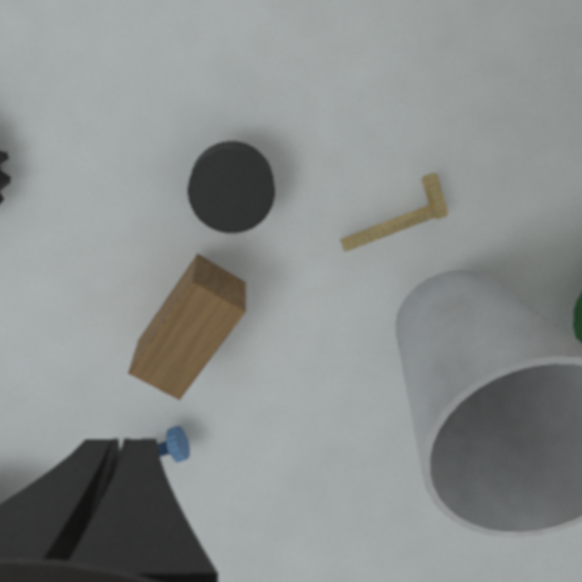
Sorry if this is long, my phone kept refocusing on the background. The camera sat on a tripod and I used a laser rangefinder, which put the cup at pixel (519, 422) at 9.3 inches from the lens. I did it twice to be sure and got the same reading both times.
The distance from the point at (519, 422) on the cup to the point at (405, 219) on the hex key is 3.5 inches.
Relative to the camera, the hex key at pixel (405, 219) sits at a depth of 9.2 inches.
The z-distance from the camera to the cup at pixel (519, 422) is 9.3 inches.
